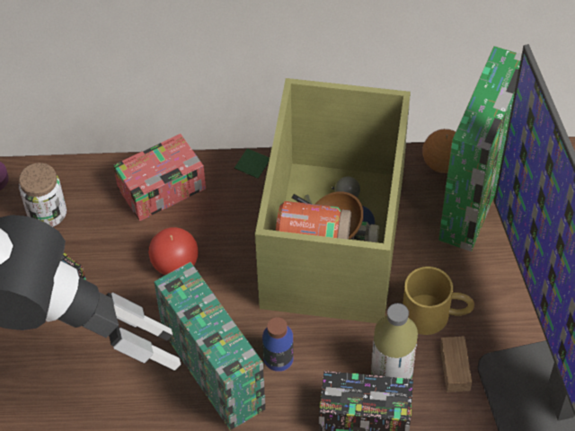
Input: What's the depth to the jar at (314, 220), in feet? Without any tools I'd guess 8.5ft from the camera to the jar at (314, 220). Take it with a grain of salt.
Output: 7ft
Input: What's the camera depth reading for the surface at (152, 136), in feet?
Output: 11ft
